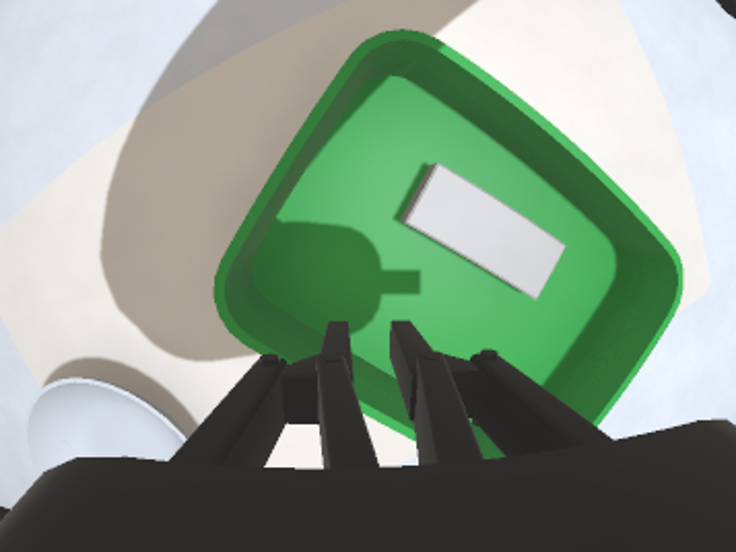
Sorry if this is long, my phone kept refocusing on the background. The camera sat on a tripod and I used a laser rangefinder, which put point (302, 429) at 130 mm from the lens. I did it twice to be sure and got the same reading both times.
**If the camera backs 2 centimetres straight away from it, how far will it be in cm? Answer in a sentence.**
It works out to 15 centimetres.

